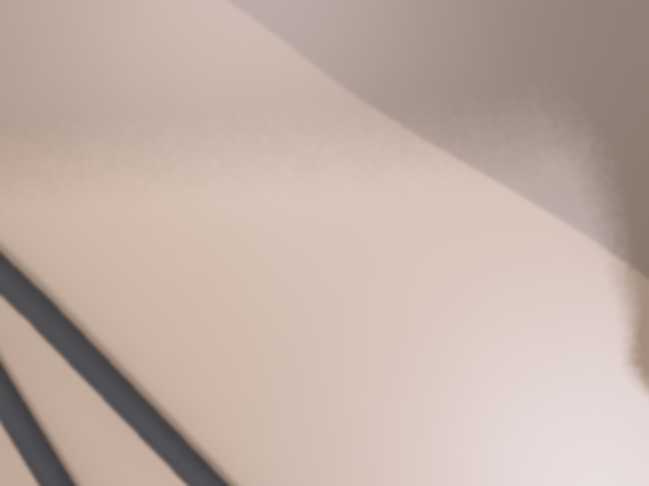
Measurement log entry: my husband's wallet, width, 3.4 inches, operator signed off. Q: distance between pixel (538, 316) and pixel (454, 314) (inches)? 0.3 inches
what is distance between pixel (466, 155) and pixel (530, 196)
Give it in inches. 0.3 inches
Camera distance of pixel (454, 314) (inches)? 4.4 inches
